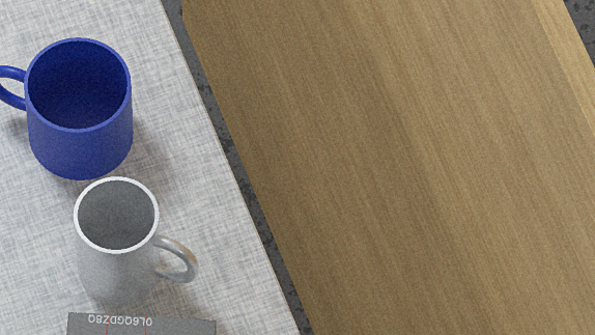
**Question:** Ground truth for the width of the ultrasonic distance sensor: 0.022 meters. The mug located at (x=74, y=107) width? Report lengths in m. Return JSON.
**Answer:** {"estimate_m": 0.09}

